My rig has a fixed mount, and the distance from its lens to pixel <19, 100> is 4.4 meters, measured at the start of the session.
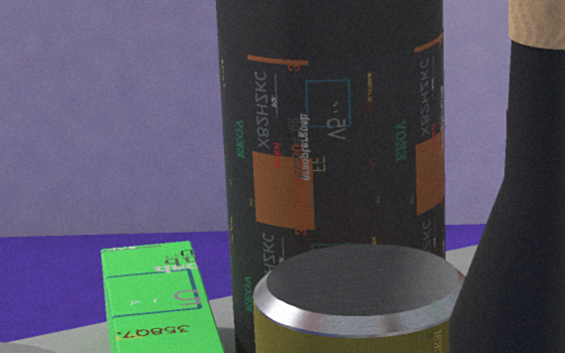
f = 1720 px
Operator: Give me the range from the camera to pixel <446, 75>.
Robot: 4.339 meters
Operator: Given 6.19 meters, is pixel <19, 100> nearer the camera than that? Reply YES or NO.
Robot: YES
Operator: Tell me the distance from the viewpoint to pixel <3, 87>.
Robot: 4.39 meters
